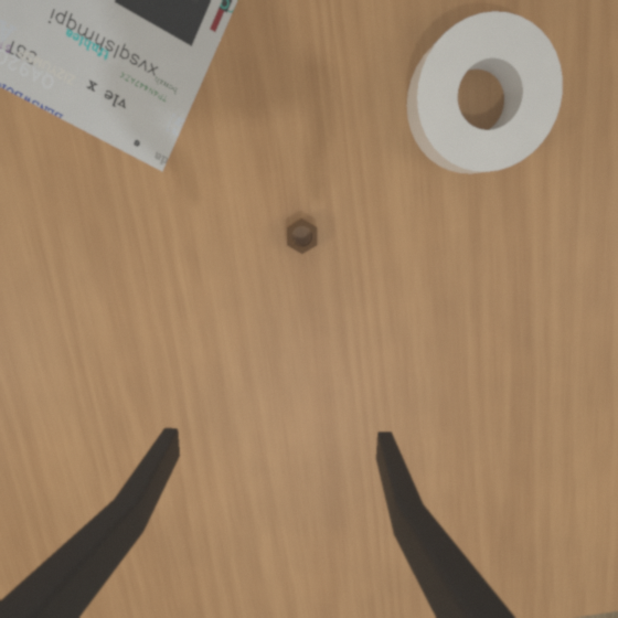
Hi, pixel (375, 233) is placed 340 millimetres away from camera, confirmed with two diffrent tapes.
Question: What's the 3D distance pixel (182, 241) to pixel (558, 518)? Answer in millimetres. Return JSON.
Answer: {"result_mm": 401}

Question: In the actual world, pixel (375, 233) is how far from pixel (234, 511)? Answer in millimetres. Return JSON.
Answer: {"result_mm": 260}

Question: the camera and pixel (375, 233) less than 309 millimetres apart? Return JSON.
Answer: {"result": false}

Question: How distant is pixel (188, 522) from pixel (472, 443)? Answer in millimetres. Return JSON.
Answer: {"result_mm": 251}

